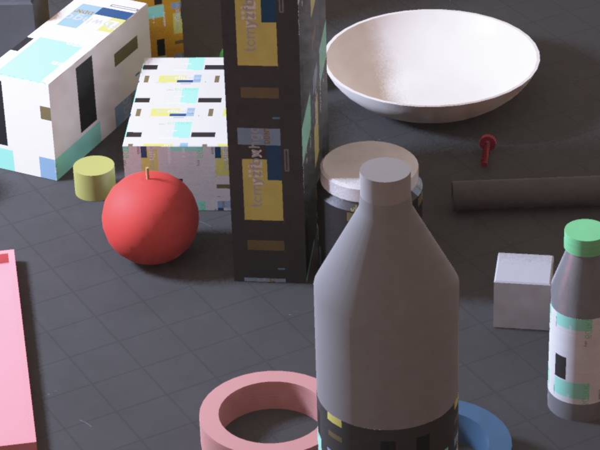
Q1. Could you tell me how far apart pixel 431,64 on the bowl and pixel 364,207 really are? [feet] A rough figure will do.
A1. Approx. 3 feet

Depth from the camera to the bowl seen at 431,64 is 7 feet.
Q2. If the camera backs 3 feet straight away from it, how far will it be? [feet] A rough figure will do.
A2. 10 feet

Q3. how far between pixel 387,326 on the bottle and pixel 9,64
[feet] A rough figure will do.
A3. Approx. 2 feet

